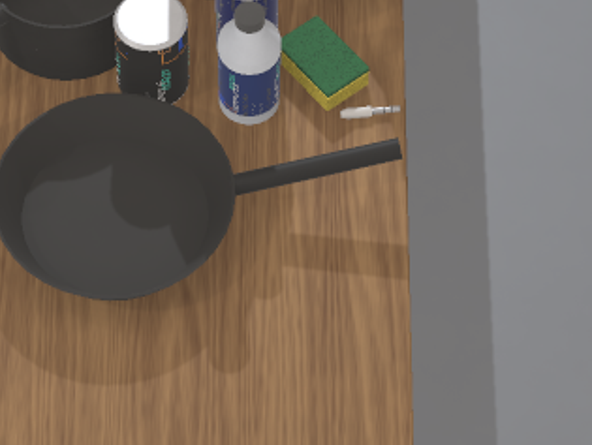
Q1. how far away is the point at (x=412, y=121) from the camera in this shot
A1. 11 ft

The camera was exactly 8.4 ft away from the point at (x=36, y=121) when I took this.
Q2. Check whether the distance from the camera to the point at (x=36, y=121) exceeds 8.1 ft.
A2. Yes

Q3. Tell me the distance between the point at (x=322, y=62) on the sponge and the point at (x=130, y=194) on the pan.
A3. 0.8 ft

